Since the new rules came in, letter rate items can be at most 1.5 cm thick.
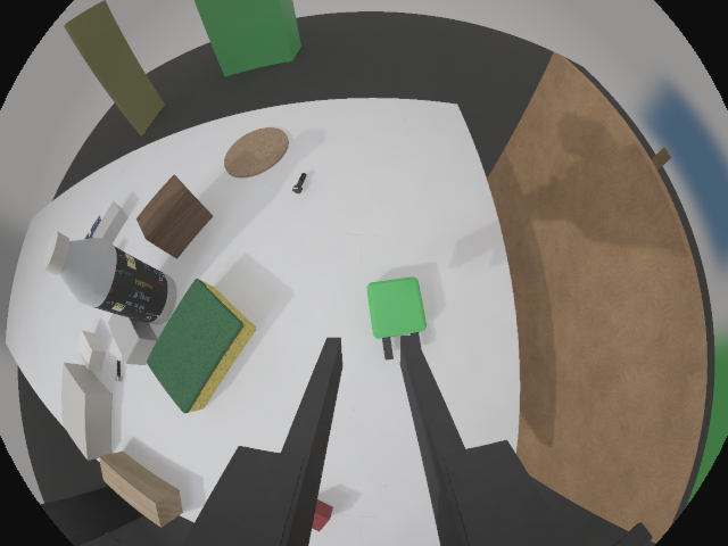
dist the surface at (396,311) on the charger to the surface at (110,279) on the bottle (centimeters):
22.9
